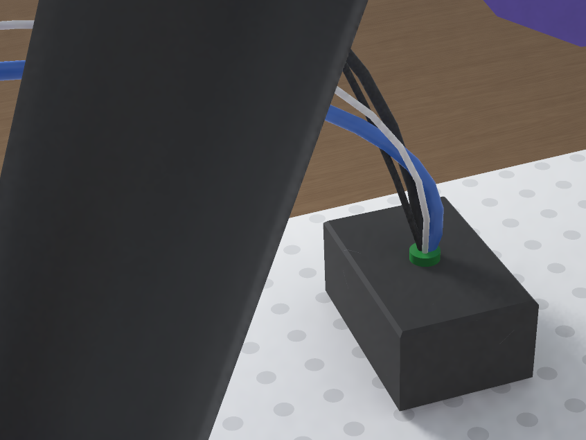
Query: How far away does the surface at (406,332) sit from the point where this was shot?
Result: 0.533 m
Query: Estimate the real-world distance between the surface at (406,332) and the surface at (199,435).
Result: 0.259 m
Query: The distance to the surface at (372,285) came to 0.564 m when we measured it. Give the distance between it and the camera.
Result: 0.564 m
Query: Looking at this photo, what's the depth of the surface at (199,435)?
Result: 0.285 m
